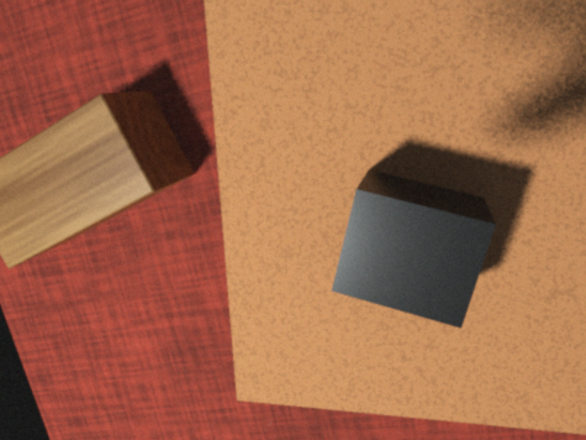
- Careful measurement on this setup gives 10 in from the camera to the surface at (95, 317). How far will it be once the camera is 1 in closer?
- That comes to 9 in.
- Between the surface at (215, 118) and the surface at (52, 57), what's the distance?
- Straight line: 3.6 in.
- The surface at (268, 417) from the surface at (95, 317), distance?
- I get 3.6 in.
